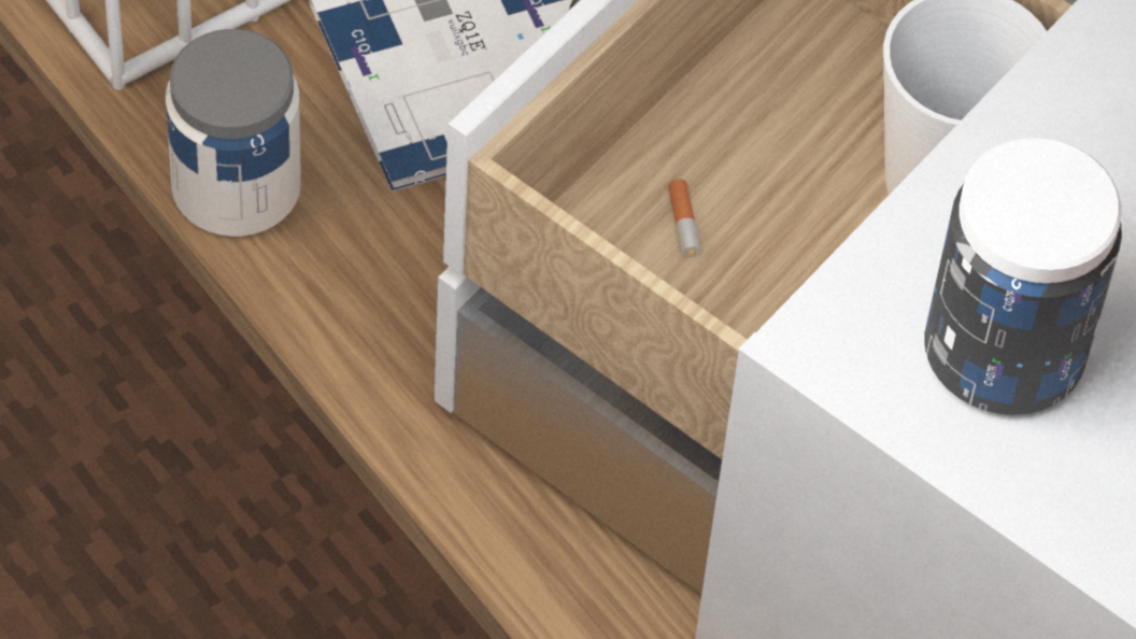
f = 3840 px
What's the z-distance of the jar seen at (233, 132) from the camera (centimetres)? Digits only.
212
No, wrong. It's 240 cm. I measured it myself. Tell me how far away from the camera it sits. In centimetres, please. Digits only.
240
